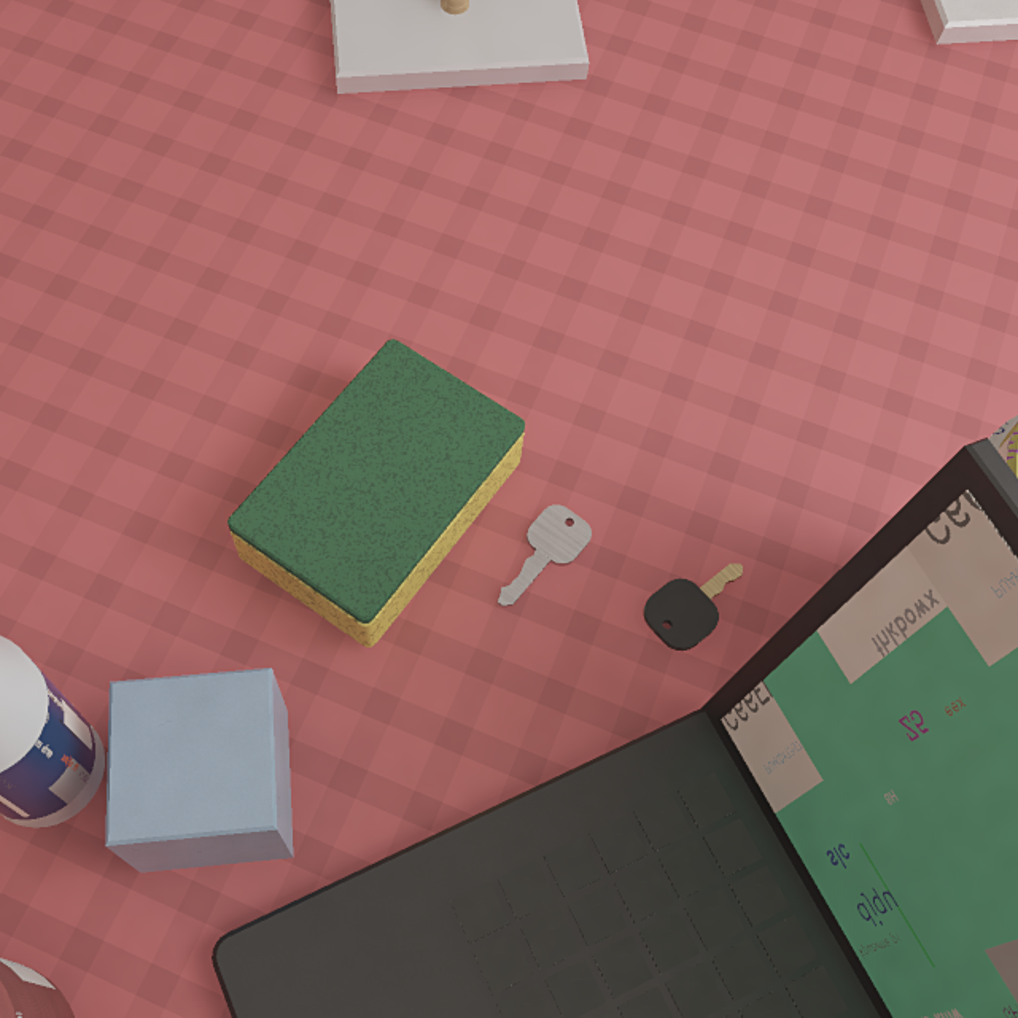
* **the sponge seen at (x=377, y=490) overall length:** 114 mm
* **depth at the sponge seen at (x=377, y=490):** 485 mm
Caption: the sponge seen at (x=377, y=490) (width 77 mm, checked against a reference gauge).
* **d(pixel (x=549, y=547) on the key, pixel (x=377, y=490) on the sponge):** 80 mm
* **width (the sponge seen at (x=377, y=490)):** 77 mm
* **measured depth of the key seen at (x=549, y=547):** 515 mm
